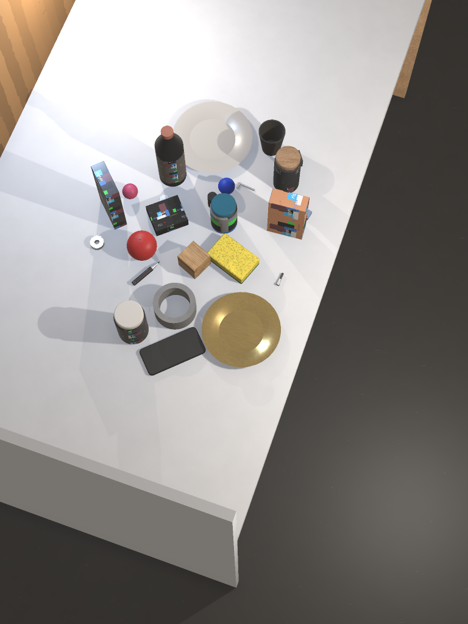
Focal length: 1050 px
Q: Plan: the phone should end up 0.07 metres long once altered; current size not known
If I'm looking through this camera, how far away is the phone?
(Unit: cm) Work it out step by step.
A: Actual span ≈ 14.9 cm
Edges: (144, 363), (201, 338)
Span in pixels = √((201 − 144)² + (363 − 338)²) = 62 px
Distance = focal length × actual span ÷ span in pixels = 1050 × 14.9 ÷ 62 = 252.3 cm
